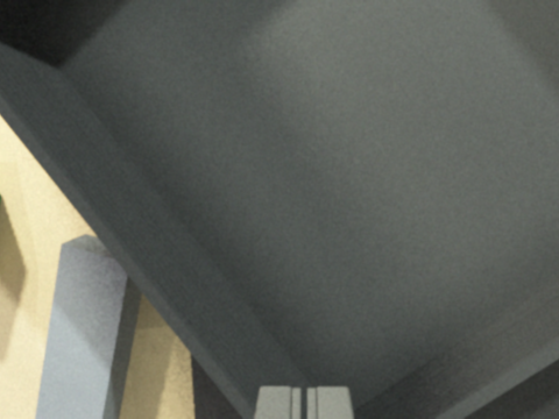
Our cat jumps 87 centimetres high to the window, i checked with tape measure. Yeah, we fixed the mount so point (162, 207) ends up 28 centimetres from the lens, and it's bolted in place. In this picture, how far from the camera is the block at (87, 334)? 29 centimetres
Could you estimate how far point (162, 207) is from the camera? 28 centimetres
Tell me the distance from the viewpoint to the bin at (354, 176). 26 centimetres
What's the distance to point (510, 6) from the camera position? 24 centimetres
